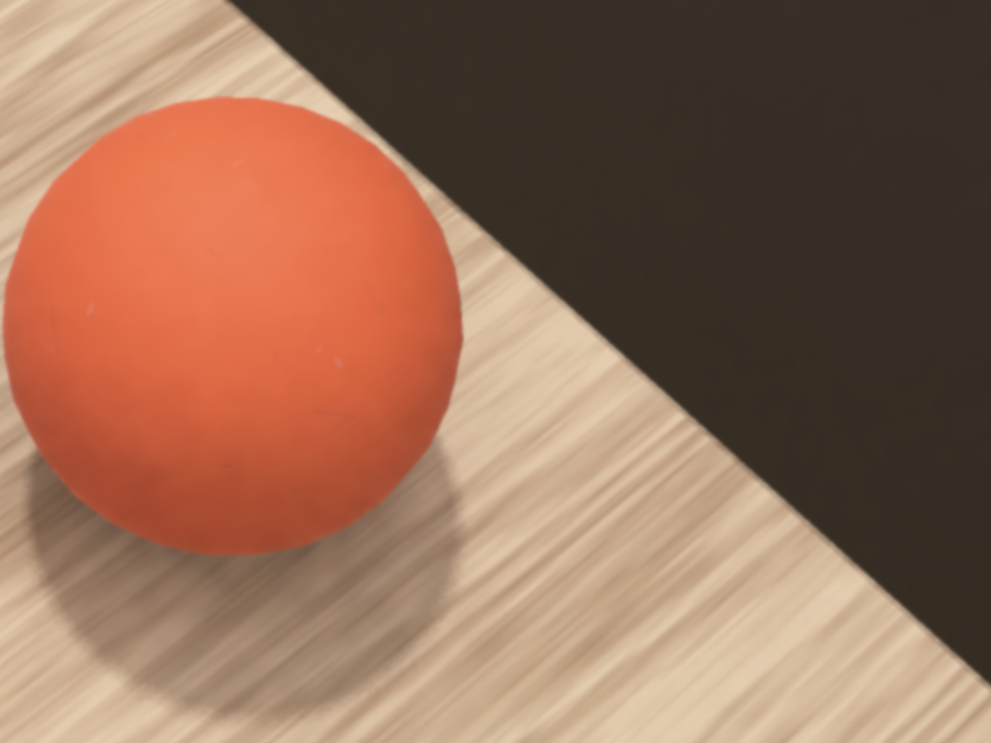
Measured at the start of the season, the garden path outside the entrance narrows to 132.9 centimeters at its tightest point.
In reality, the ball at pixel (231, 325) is 5.4 centimeters wide.
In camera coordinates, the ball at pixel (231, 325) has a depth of 23.6 centimeters.
